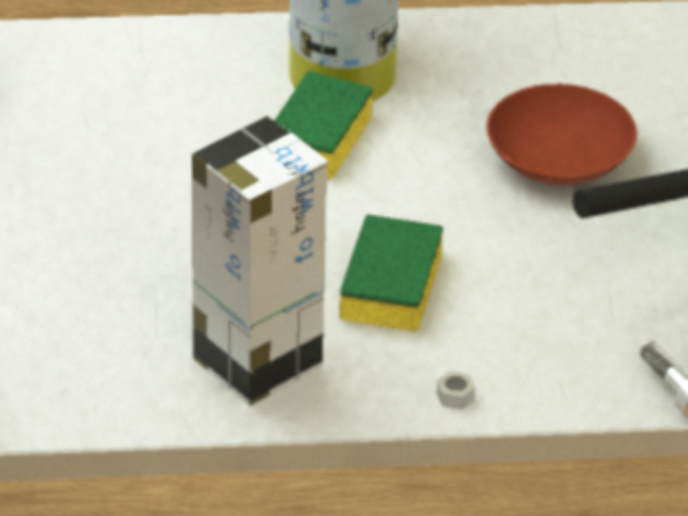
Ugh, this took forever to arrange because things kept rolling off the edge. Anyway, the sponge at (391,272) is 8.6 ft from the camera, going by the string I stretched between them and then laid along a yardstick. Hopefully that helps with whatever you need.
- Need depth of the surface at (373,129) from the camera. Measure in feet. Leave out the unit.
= 9.1
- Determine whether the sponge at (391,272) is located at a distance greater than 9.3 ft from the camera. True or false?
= false
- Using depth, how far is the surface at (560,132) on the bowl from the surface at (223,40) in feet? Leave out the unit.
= 0.9
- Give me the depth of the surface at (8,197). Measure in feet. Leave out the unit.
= 8.9
